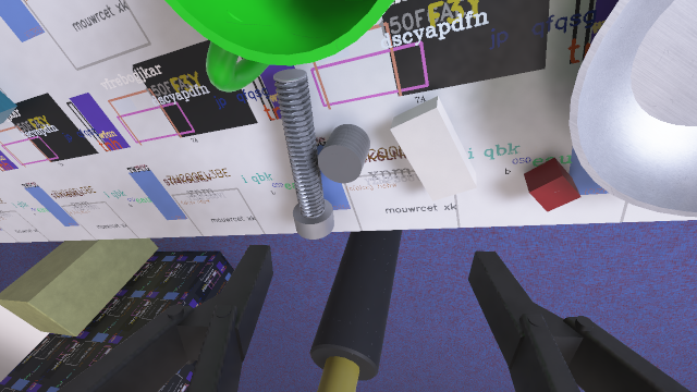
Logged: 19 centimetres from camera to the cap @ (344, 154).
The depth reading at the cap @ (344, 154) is 19 centimetres.
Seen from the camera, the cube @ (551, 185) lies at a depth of 17.9 centimetres.
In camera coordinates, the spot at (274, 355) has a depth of 239.4 centimetres.
